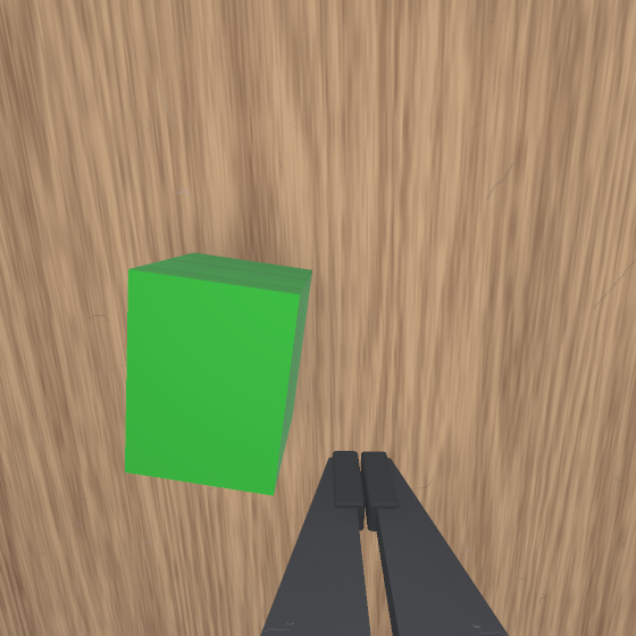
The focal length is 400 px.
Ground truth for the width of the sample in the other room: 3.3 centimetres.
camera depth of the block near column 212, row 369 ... 13.7 centimetres
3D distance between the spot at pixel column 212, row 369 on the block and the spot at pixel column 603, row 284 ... 17.5 centimetres
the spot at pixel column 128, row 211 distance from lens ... 18.4 centimetres
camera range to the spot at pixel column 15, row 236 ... 19 centimetres
